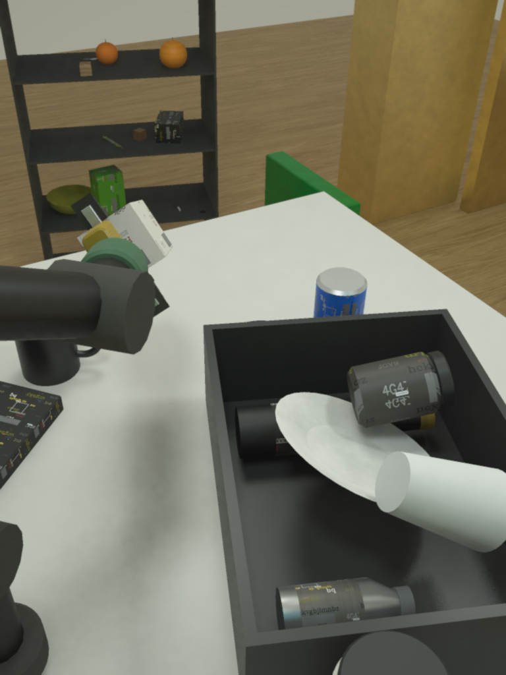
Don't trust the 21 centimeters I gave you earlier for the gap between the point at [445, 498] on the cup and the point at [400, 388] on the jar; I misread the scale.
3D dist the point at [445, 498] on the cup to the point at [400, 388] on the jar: 16.6 centimeters
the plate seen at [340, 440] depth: 74.3 centimeters
